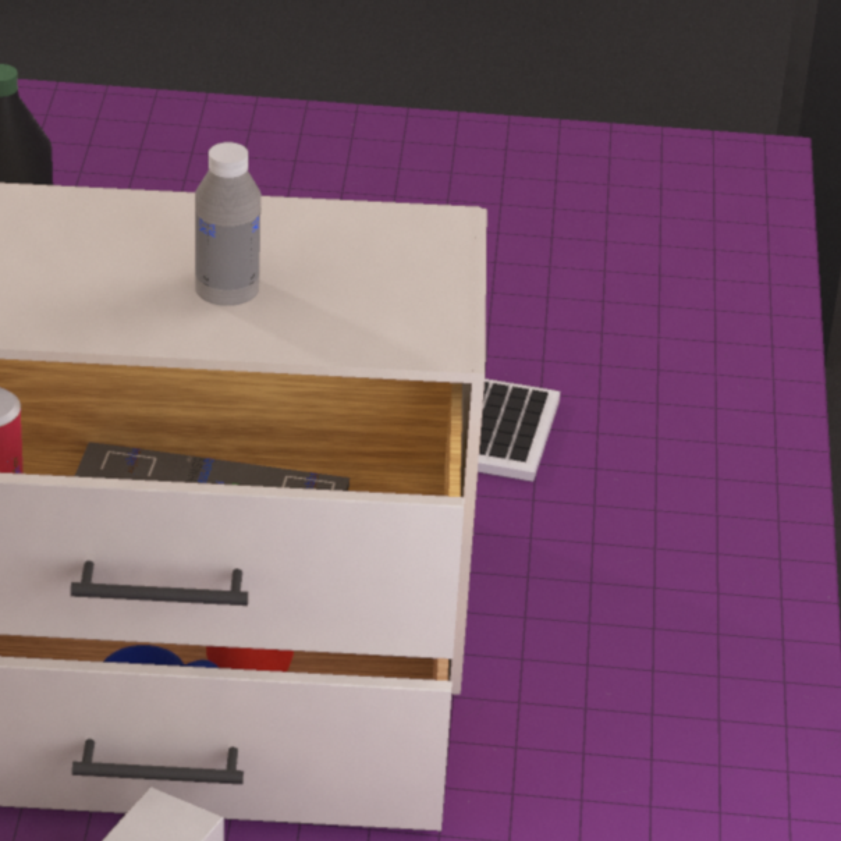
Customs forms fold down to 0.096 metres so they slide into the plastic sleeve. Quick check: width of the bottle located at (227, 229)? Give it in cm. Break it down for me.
Depth ~ 228.5 cm
Opposite edges: (195, 224), (259, 224)
Size in the image = 259 - 195 = 64 px
Focal length ~ 2940 px
Actual size = depth * size in the image / focal length = 228.5 * 64 / 2940 = 5.0 cm
